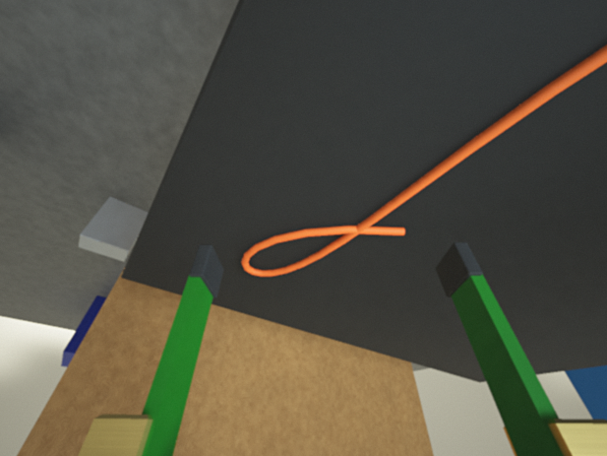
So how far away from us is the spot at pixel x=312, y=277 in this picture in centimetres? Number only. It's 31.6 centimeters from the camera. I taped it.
31.6
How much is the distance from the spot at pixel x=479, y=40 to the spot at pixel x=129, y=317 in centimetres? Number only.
62.6
